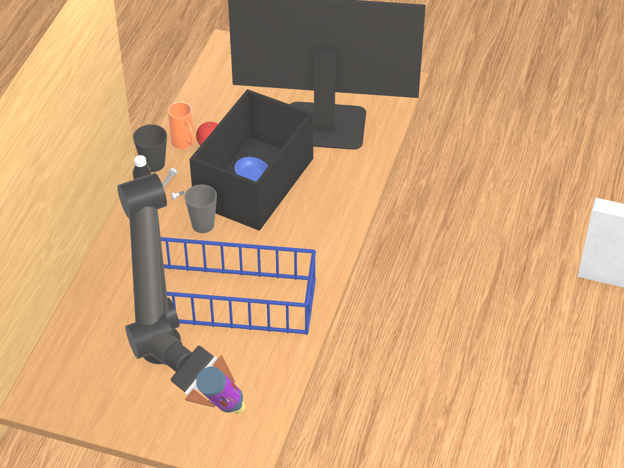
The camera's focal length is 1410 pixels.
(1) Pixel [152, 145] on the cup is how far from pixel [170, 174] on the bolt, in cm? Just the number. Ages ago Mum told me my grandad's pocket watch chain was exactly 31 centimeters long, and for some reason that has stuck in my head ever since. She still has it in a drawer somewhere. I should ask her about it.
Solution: 11
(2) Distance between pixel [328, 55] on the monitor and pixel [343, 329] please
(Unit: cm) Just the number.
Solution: 110
